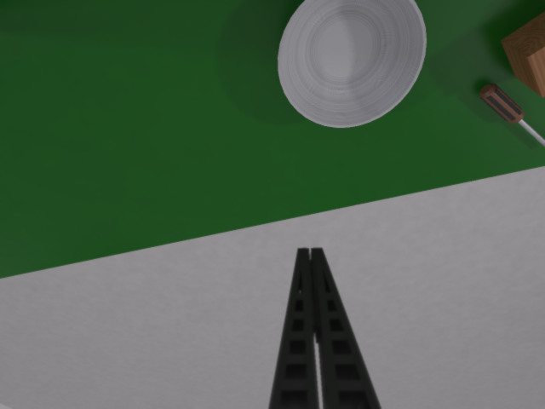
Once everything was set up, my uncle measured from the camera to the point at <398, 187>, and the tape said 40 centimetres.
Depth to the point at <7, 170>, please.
Approximately 39.9 centimetres
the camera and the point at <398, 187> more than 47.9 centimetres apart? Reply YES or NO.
NO
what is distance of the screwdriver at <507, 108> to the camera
Approximately 31.4 centimetres
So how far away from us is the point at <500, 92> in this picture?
Approximately 30.6 centimetres
